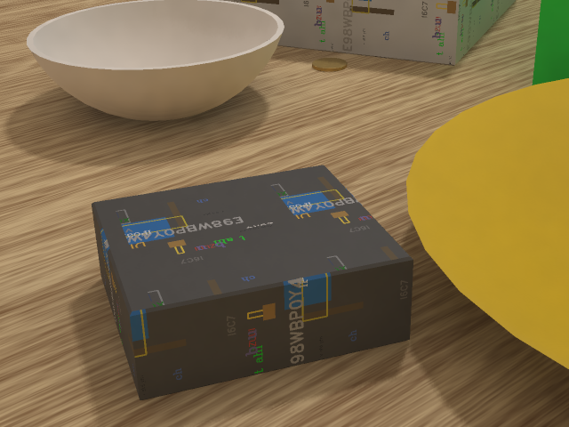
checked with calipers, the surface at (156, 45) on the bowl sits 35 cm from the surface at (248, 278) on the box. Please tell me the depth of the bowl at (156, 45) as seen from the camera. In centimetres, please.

Depth: 62.6 cm.

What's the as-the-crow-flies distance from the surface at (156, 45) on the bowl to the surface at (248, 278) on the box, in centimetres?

Using the given value, 35 cm.

